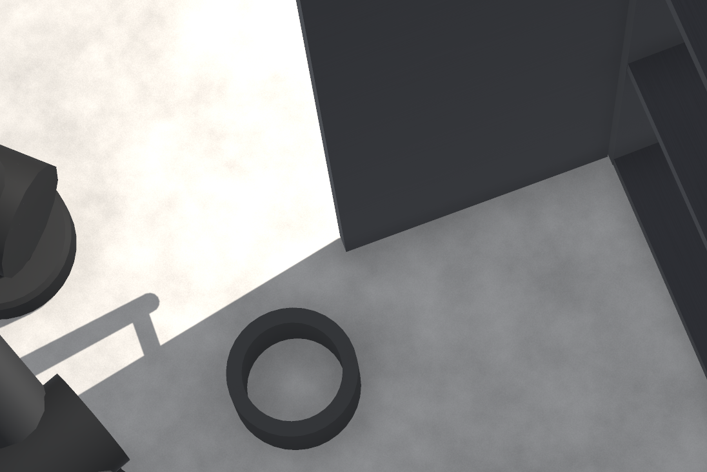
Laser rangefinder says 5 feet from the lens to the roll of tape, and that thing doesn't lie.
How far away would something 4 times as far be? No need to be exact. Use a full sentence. It works out to 20 feet.
